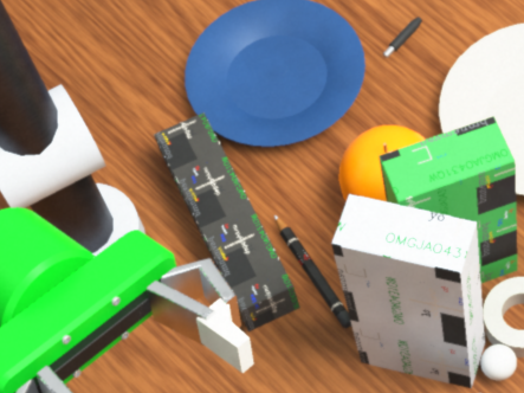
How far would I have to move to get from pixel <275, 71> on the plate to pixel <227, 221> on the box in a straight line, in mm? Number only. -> 171
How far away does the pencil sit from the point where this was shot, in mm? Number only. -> 1183
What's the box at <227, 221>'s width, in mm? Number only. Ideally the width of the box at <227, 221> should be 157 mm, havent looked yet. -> 45
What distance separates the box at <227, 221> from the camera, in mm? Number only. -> 1174
